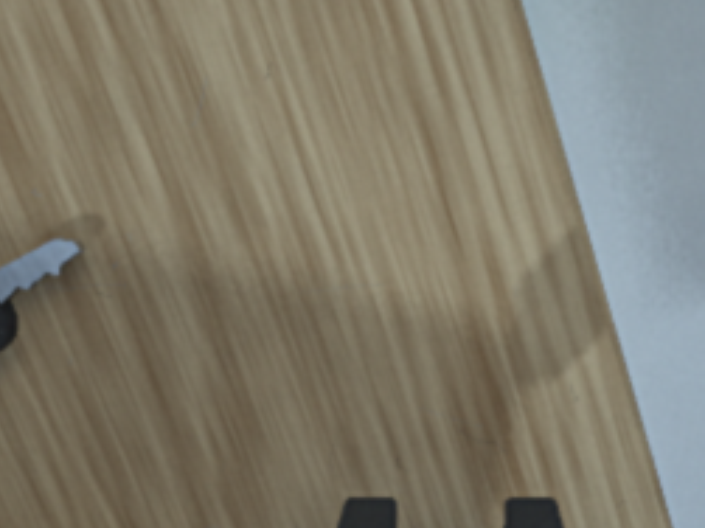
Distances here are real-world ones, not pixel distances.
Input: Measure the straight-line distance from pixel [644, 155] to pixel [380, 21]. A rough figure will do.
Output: about 0.84 m
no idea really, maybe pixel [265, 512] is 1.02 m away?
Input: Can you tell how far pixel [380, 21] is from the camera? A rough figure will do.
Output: about 0.13 m
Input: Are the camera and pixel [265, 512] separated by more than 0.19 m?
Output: no
